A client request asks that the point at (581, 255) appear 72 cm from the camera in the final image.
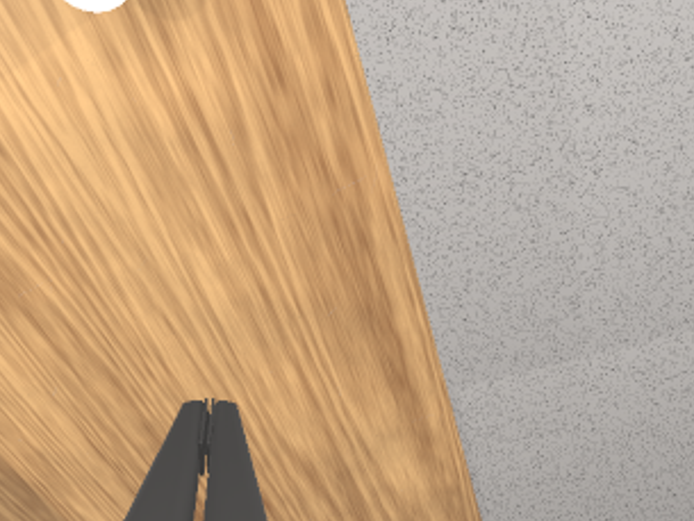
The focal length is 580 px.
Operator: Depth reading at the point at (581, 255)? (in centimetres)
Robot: 134 cm.
